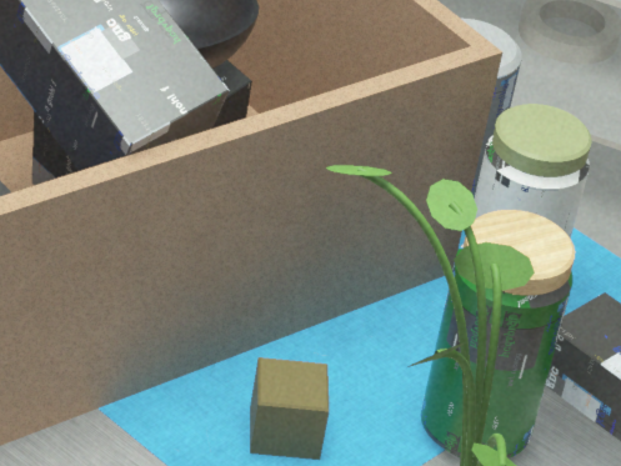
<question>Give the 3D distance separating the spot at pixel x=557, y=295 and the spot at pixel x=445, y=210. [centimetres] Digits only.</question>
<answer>22.2</answer>
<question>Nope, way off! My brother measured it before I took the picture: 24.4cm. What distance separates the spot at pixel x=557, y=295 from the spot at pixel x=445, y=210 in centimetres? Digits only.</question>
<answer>24.4</answer>
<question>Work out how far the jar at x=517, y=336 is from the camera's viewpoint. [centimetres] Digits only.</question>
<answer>140</answer>
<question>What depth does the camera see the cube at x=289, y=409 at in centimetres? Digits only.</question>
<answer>142.4</answer>
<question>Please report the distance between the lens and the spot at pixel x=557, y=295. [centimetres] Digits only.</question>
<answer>139.6</answer>
